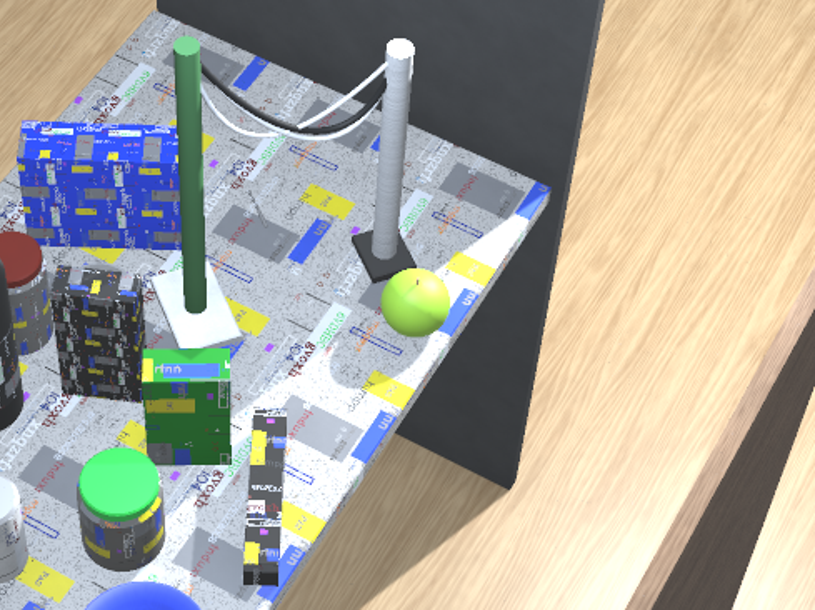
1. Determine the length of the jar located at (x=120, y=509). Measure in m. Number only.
0.13
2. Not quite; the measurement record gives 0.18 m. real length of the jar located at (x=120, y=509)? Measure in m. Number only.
0.18
